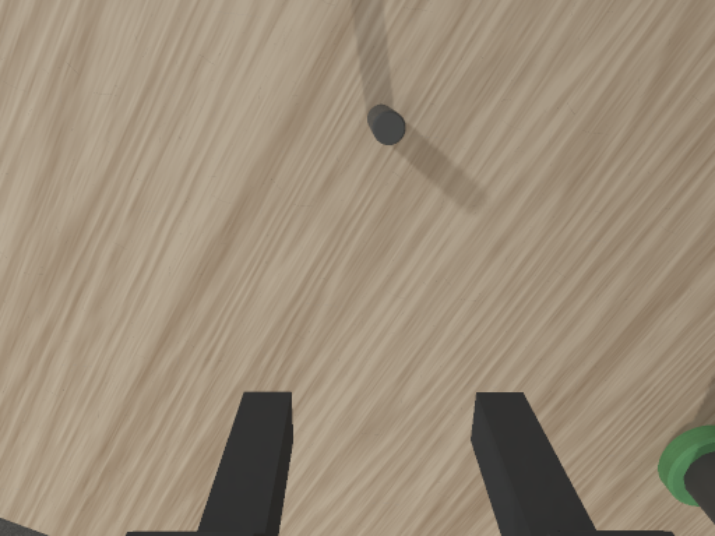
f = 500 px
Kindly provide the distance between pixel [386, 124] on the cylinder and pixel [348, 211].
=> approx 110 millimetres
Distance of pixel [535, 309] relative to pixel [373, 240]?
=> Straight line: 161 millimetres.
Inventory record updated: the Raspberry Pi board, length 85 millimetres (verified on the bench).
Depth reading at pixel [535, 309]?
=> Pixel [535, 309] sits about 452 millimetres away.
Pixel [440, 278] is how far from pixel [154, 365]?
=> It comes to 273 millimetres.
